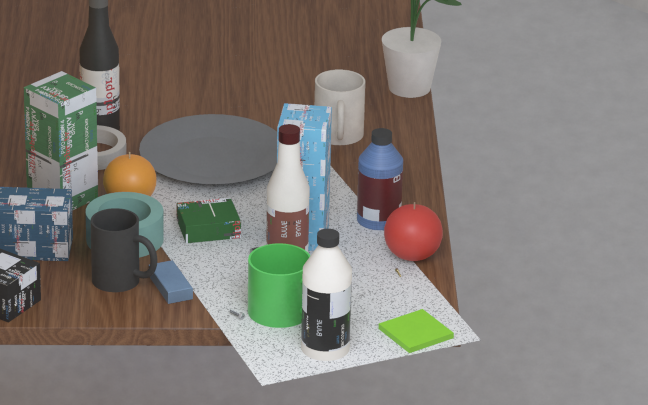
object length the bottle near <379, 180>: 0.15 metres.
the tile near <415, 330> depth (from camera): 4.07 metres.
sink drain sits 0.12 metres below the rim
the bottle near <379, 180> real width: 0.06 metres.
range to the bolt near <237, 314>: 4.1 metres.
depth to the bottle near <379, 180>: 4.29 metres.
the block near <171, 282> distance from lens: 4.15 metres.
